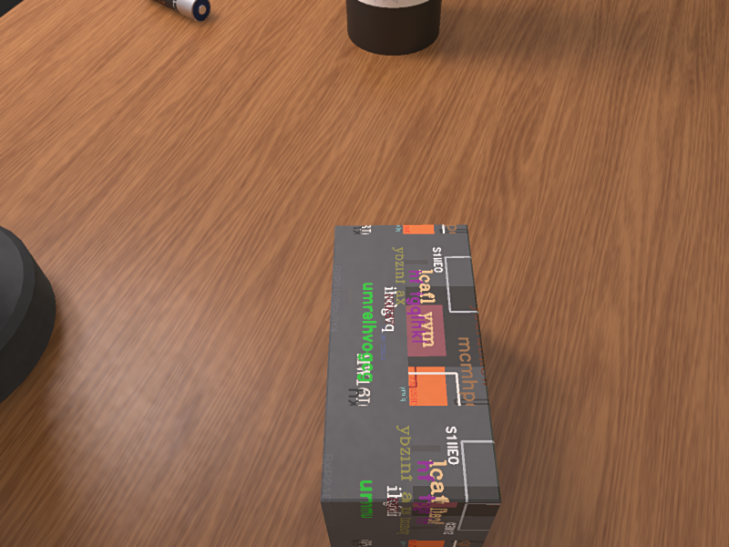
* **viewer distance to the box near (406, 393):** 9.3 inches
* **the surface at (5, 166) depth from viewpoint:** 16.9 inches
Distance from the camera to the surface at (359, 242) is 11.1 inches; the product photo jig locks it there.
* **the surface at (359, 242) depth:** 11.1 inches
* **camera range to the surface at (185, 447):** 11.9 inches
